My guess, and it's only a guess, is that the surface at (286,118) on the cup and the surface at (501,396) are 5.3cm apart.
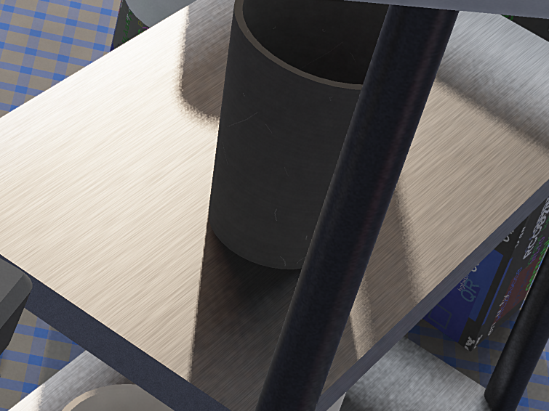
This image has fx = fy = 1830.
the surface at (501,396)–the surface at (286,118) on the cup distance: 36.4cm
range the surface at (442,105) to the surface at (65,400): 24.4cm
